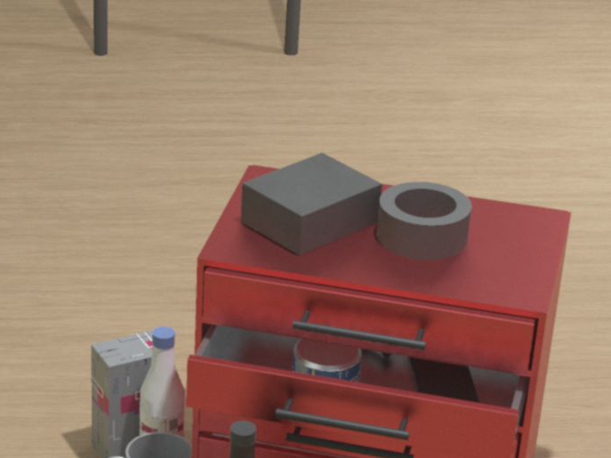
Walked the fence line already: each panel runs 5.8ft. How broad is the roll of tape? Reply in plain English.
The width of the roll of tape is 0.4ft.

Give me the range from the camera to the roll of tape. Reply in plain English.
The roll of tape has a depth from the camera of 7.6ft.

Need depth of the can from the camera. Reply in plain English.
The can sits 7.8ft from the camera.

